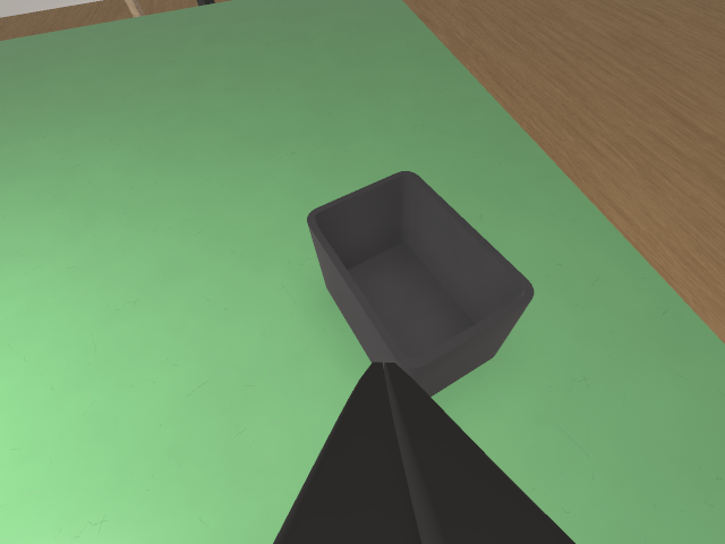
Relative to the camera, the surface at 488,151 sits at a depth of 16.3 inches.
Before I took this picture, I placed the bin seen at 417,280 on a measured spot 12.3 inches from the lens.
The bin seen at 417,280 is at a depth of 12.3 inches.
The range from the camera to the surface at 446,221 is 9.9 inches.
